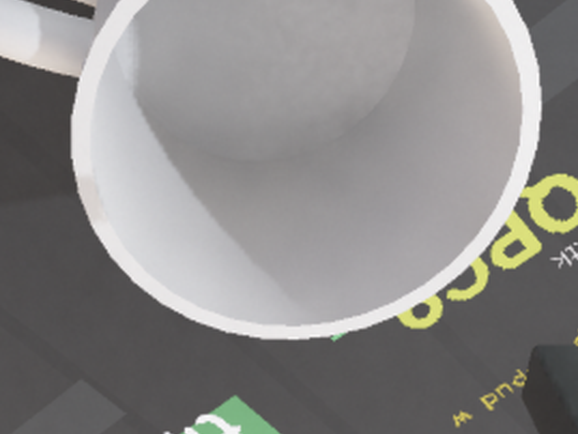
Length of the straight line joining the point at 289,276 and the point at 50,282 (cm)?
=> Looks like 9cm.
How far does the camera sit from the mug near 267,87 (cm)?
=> The mug near 267,87 sits about 22cm away.
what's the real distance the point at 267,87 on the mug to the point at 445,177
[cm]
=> That's roughly 6cm.
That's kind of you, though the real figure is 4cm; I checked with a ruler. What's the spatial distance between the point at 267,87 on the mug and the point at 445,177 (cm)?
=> I'll go with the given 4cm.
